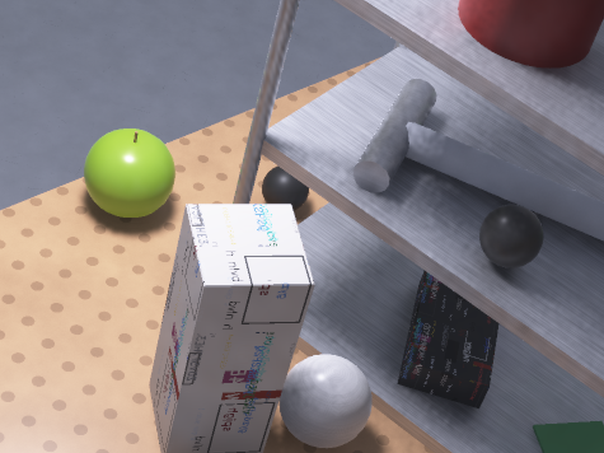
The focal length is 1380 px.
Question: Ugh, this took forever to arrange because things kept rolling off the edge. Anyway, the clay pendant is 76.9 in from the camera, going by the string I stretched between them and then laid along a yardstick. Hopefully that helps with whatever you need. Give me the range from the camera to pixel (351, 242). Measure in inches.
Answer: 44.8 in

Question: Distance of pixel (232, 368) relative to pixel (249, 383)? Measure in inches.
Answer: 0.9 in

